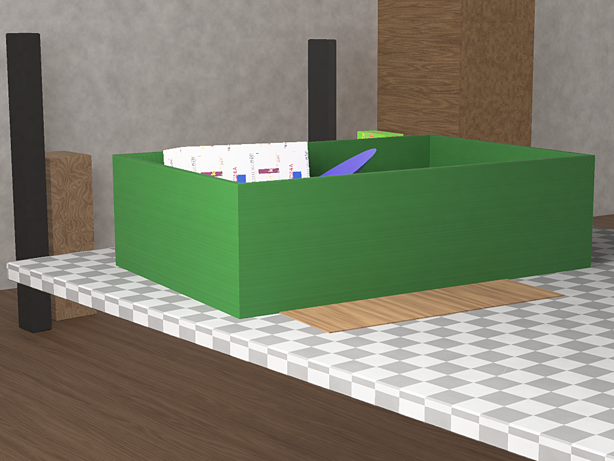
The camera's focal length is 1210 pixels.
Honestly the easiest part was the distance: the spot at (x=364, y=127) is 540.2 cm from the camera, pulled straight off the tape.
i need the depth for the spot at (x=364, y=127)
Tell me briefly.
I'll go with the given 540.2 cm.
